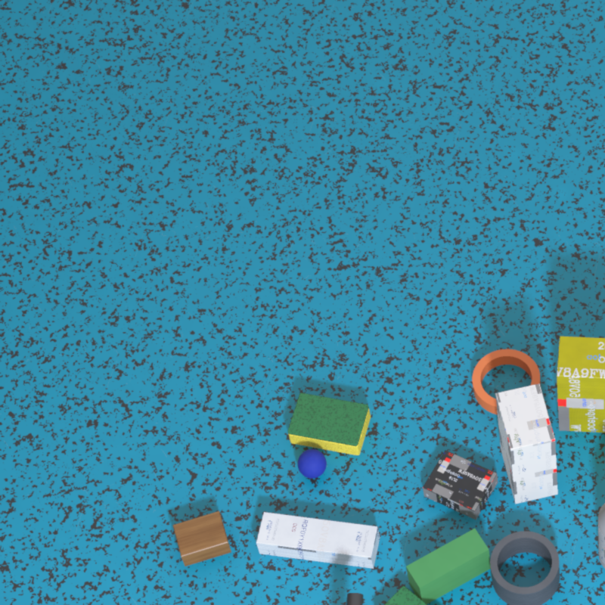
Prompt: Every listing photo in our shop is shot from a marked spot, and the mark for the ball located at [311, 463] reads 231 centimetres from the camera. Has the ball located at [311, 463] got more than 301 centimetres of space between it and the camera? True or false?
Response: false

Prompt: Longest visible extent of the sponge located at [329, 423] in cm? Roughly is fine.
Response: 8 centimetres end to end.

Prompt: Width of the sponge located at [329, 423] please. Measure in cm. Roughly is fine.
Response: 6 centimetres

